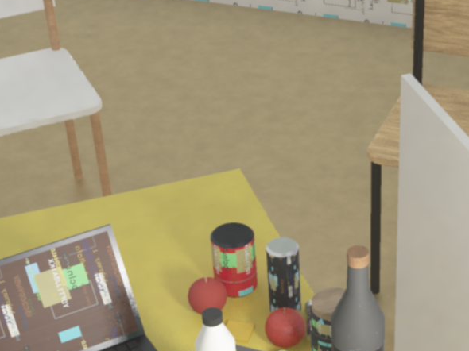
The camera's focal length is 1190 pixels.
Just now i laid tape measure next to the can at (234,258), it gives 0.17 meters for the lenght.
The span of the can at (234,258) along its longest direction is 0.17 meters.
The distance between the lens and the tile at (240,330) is 2.59 meters.
